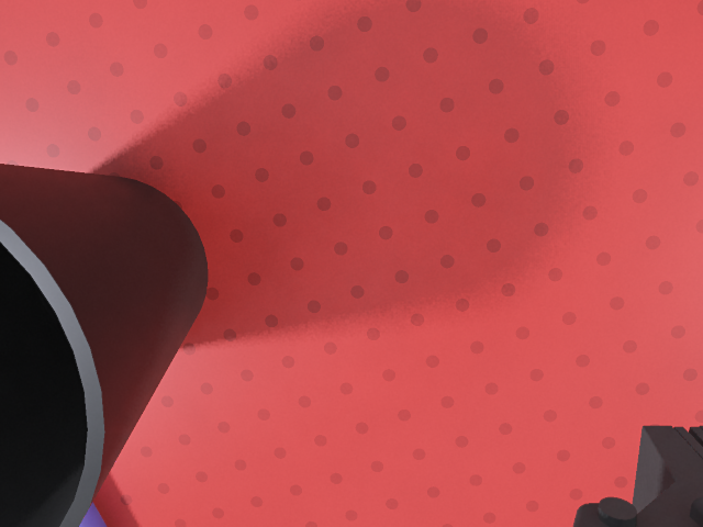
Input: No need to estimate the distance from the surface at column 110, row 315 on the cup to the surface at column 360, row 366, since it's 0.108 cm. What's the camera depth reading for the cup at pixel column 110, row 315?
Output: Approximately 0.115 m
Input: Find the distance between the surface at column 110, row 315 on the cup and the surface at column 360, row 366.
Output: It looks closer to 0.108 m, so I'd double-check that 0.108 cm.
